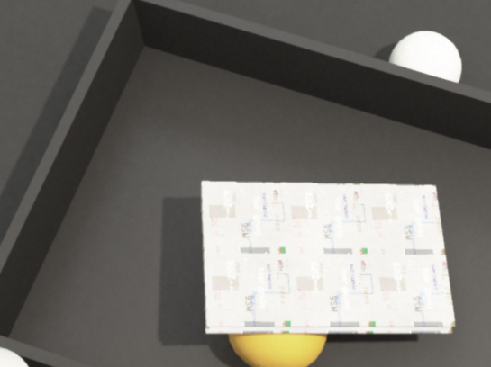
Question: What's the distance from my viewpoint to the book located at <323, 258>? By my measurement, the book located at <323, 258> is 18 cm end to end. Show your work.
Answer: Actual size ≈ 18.0 cm (your figure)
Edge pixels: (204, 257), (445, 257)
Size in the image = 445 − 204 = 241 px
Focal length ≈ 1450 px
Depth = focal length × actual size ÷ size in the image = 1450 × 18.0 ÷ 241 = 108.3 cm
